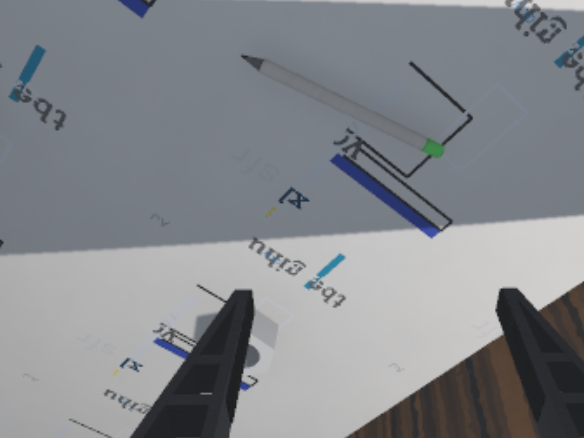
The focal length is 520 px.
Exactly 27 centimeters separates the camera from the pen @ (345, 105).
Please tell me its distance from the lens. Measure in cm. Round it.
27
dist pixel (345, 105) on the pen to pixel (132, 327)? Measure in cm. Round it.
24
